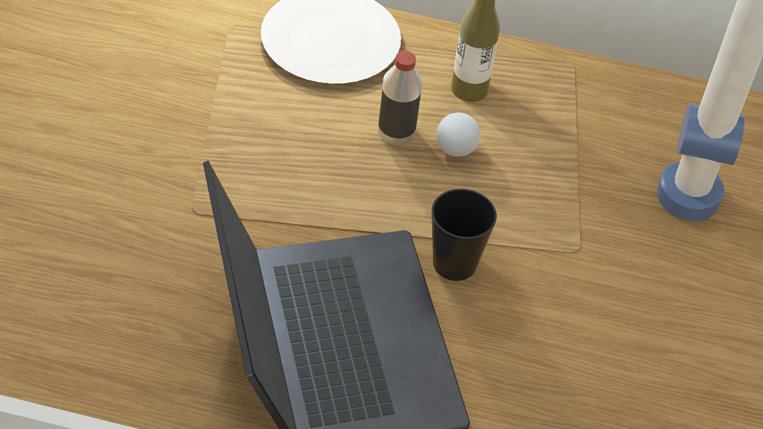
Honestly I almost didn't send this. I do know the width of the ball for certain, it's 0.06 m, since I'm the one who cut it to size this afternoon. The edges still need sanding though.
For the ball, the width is 0.06 m.
